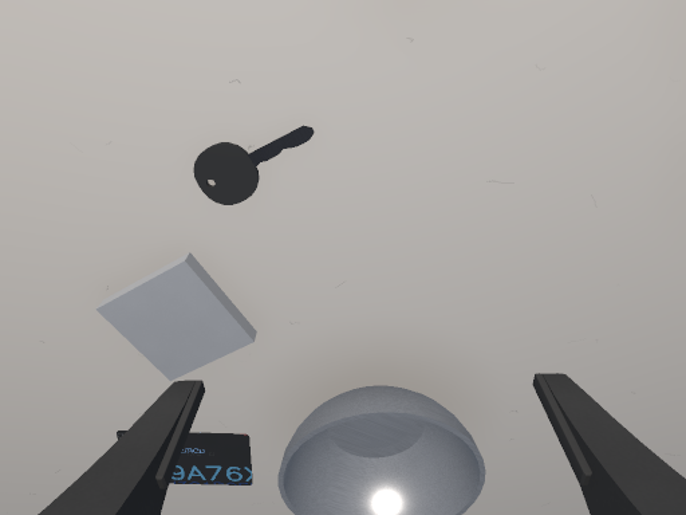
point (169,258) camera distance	22.3 cm
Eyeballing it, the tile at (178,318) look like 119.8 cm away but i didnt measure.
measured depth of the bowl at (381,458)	29.5 cm
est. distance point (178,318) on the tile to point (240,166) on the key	8.9 cm
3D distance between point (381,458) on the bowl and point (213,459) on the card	11.4 cm
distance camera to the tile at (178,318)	23.1 cm
